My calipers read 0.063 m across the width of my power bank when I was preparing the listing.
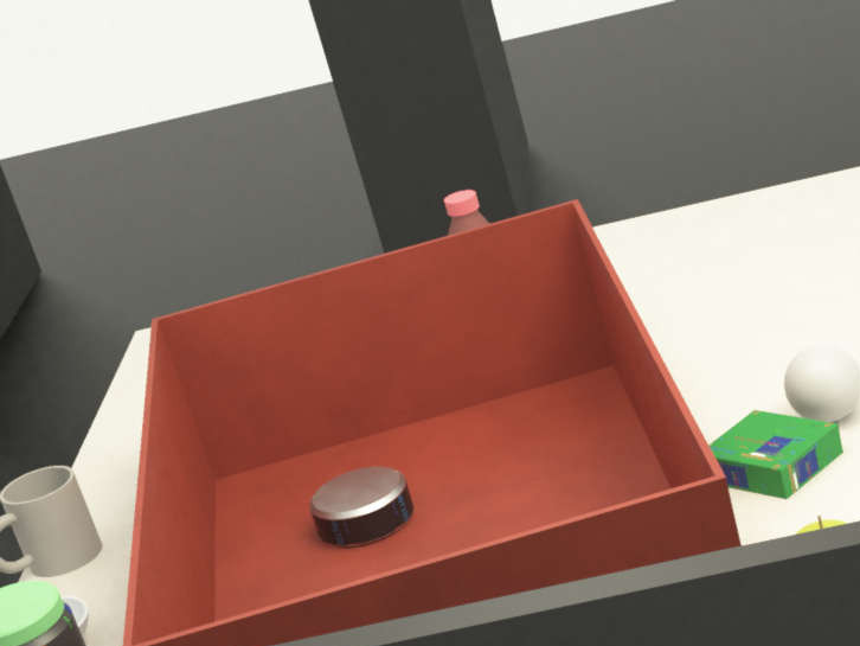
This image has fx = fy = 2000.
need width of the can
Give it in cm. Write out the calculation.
Distance ~ 168.7 cm
Opposite edges: (314, 523), (408, 491)
Span in the image = sqrt((408 - 314)**2 + (523 - 491)**2) = 99 px
Physical span = distance * span in the image / focal length = 168.7 * 99 / 2000 = 8.4 cm
